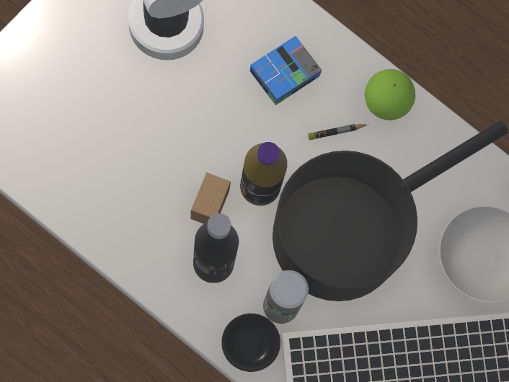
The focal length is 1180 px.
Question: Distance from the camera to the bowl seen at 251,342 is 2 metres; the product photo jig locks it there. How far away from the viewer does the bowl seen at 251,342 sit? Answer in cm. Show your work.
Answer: Depth ≈ 200.0 cm (given)
Answer: 200.0 cm
